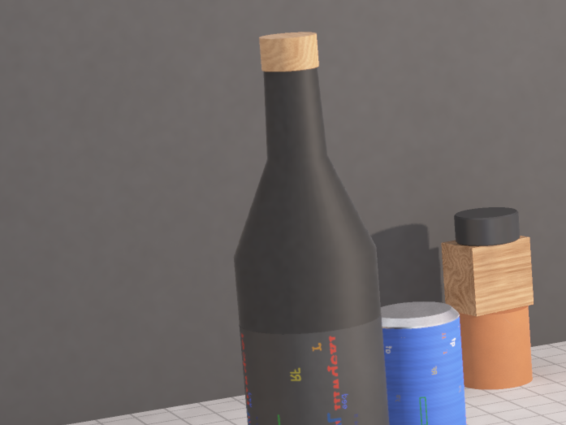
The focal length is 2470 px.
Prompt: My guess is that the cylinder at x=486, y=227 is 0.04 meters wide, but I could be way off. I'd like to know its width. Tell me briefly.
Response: Around 0.05 meters across.

